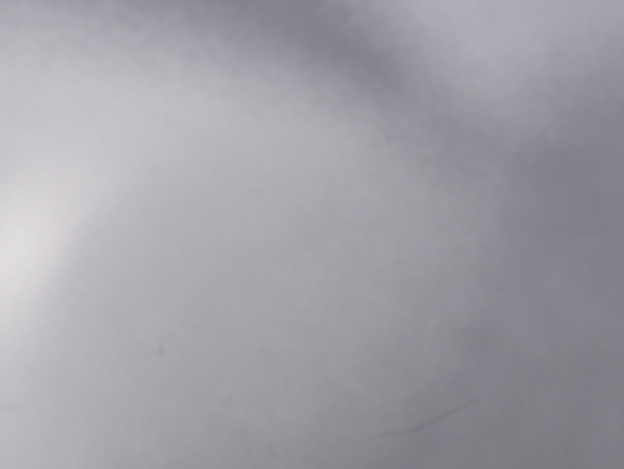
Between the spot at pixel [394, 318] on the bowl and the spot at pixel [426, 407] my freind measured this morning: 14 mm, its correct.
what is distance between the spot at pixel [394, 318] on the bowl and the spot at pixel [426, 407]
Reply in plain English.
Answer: 14 mm
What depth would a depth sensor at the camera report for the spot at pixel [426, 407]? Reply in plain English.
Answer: The camera is 191 mm from the spot at pixel [426, 407].
